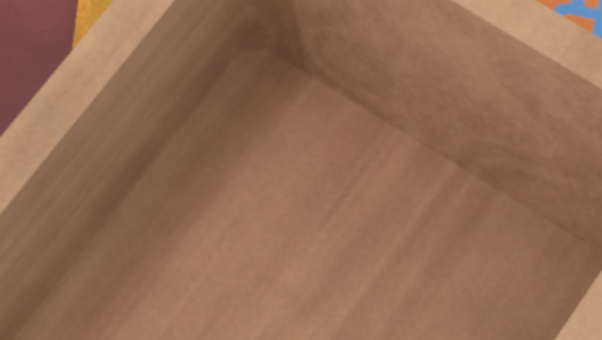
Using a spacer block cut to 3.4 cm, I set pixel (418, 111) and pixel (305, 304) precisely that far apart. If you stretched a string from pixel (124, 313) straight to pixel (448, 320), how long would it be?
Approx. 4.8 cm.
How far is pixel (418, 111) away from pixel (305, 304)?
3.4 cm.
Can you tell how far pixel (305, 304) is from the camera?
Approx. 36.7 cm.
